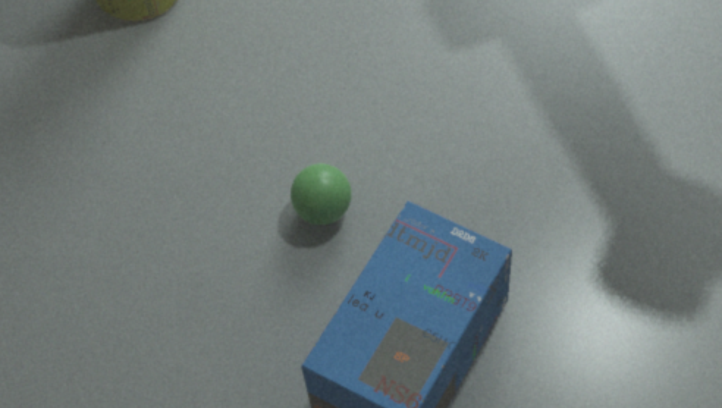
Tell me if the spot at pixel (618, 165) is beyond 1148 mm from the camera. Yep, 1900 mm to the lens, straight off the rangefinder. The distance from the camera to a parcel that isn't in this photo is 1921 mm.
Yes
